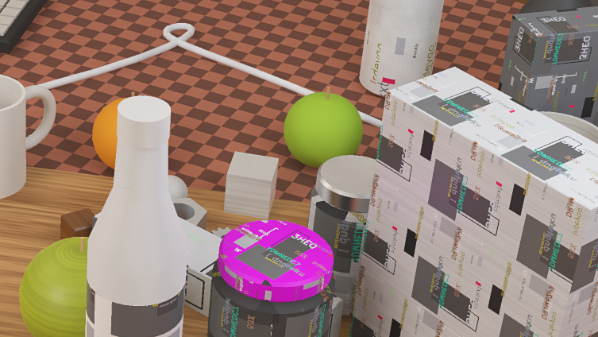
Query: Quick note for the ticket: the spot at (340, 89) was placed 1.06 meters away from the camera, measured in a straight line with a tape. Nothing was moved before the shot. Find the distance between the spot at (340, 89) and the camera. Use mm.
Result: 1060mm.
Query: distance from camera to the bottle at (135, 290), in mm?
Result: 656mm.
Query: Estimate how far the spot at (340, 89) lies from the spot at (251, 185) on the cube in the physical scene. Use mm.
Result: 194mm.
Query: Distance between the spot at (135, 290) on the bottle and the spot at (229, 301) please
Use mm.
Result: 57mm.
